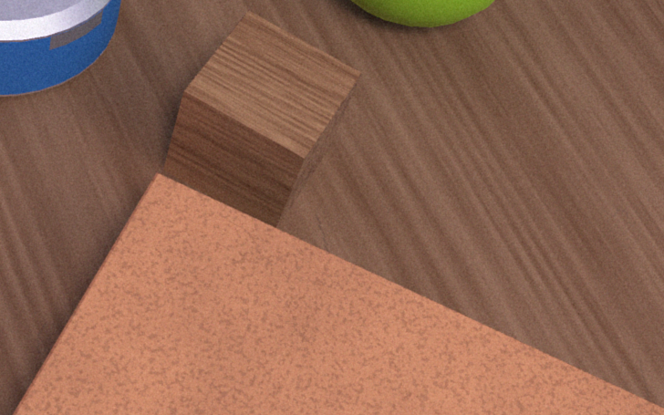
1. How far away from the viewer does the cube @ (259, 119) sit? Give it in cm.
Depth: 37 cm.
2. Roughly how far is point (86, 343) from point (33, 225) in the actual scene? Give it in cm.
It's about 7.3 cm.
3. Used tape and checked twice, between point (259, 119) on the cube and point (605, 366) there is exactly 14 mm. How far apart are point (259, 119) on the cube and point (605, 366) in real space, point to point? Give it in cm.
Roughly 13.6 cm. The 14 mm figure must have the wrong number or unit.
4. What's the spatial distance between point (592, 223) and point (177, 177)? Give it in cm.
14.3 cm or so.
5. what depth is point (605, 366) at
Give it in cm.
40.3 cm from the camera.
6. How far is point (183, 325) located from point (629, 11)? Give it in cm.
Estimated: 25.8 cm.
